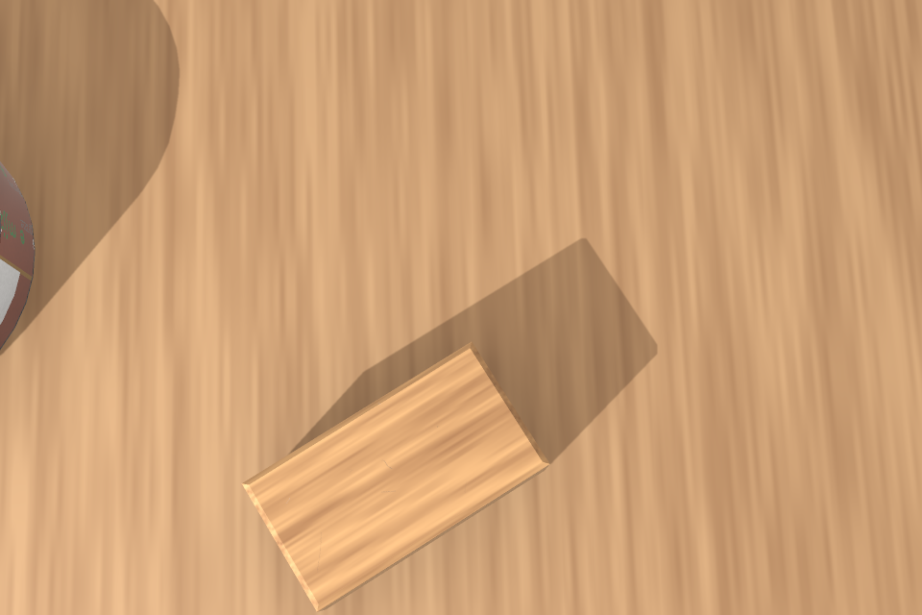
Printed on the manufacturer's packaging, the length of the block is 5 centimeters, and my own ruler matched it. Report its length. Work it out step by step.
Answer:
Actual span ≈ 5.0 cm (as stated)
No estimate is needed, so the answer is 5.0 cm.
